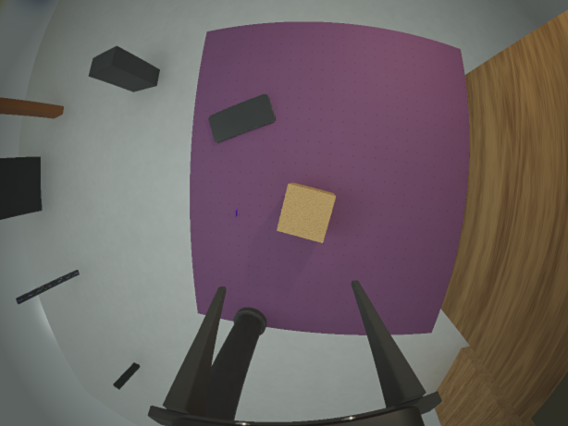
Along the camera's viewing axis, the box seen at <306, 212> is 42.1 cm out.
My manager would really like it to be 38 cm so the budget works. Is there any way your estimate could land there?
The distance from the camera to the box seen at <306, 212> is 42.1 cm.
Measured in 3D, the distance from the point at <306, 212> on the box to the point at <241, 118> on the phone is 25.9 cm.
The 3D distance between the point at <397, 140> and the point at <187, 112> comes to 131.1 cm.
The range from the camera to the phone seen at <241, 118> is 48.4 cm.
